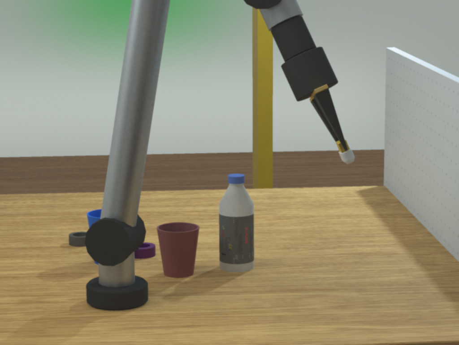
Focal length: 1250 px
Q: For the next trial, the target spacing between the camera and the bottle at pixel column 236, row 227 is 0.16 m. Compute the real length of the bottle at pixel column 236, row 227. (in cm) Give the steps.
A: Distance from the camera ≈ 226.4 cm
Opposite edges: (236, 174), (236, 272)
Span in pixels = 272 - 174 = 98 px
True span = distance from the camera × span in pixels / focal length = 226.4 × 98 / 1250 = 17.7 cm
